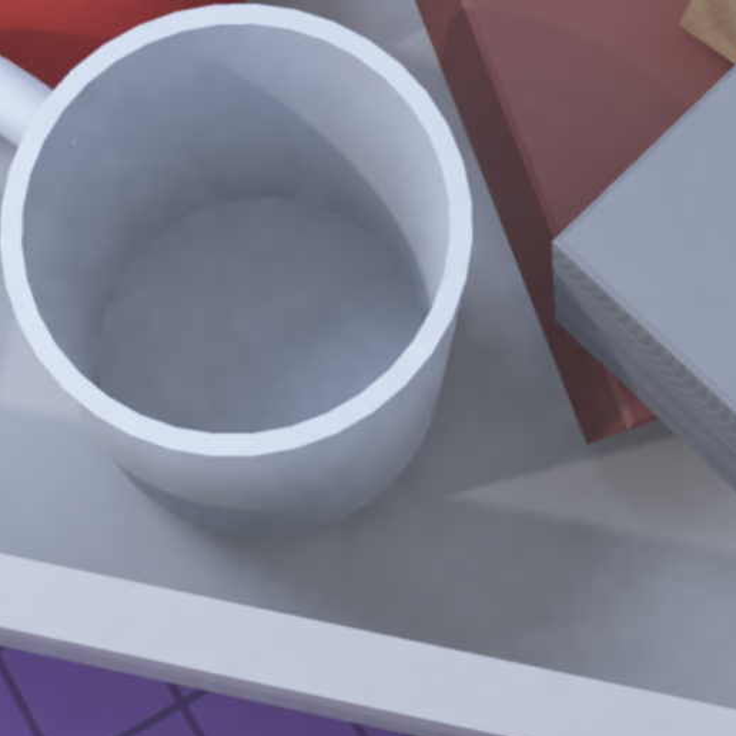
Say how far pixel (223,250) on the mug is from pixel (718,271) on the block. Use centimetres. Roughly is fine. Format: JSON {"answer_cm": 11}
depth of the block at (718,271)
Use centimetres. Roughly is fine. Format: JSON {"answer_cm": 23}
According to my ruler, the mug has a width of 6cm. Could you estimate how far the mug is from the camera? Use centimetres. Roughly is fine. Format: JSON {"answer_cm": 29}
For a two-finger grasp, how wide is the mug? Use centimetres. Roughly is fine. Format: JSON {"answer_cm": 6}
